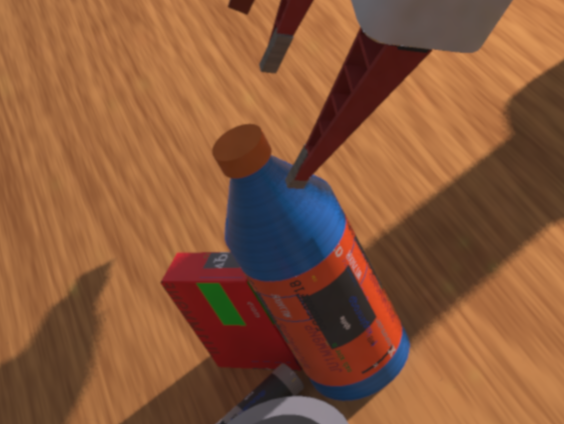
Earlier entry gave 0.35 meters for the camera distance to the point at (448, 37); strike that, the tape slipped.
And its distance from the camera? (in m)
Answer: Somewhere near 0.414 m.
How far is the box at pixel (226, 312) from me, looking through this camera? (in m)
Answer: Estimated at 0.719 m.
